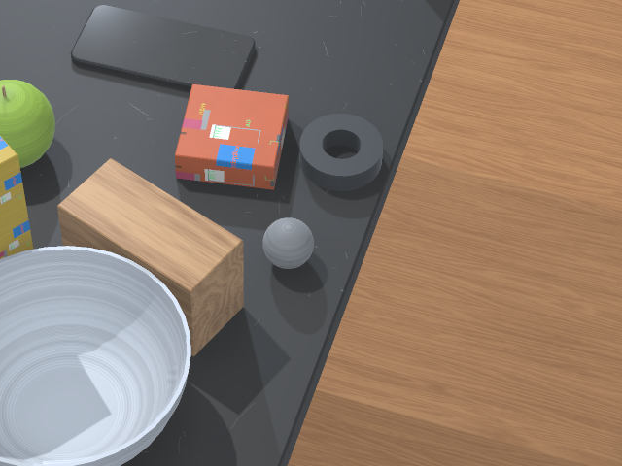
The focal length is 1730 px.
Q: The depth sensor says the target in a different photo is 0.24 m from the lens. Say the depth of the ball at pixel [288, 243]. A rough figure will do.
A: about 1.3 m
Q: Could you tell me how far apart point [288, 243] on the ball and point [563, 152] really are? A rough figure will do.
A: about 1.2 m
